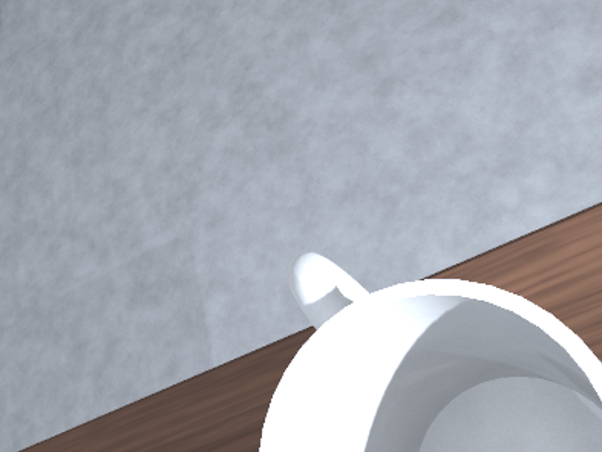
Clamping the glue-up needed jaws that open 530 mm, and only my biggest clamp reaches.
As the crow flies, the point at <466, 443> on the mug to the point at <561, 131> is 1119 mm.
